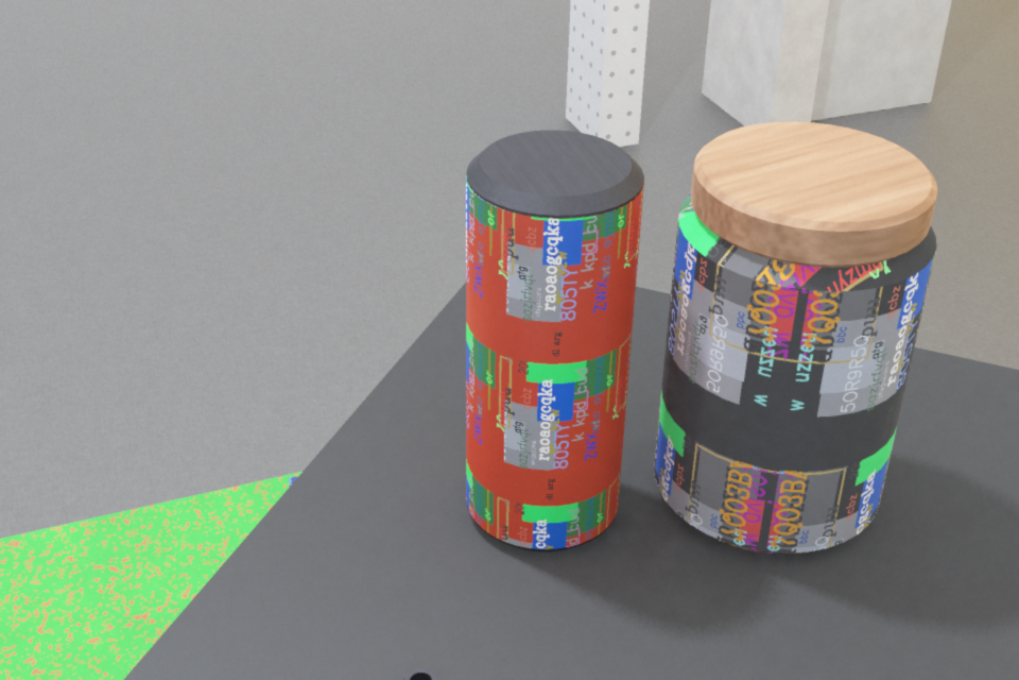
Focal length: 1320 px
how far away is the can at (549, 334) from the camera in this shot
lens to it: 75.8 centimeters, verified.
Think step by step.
Distance ≈ 75.8 cm (given)
Answer: 75.8 cm
